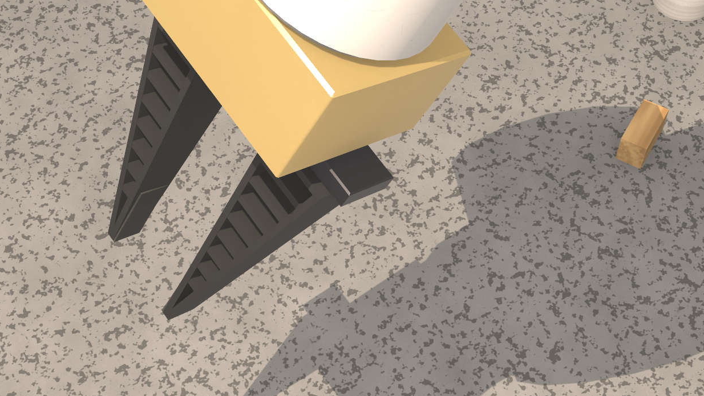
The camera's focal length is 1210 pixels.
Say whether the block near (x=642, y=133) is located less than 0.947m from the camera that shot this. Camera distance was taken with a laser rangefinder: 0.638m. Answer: yes
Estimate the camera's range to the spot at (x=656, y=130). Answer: about 0.639m
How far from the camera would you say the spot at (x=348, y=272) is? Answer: about 0.615m
